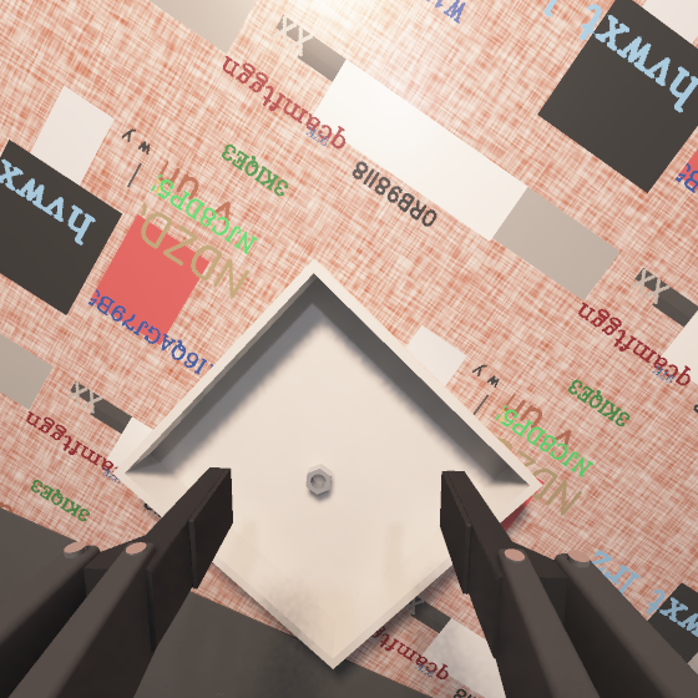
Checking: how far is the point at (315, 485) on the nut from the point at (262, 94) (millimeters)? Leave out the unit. 251
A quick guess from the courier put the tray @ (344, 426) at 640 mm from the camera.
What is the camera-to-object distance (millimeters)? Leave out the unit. 280
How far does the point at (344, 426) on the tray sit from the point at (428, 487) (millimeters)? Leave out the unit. 71
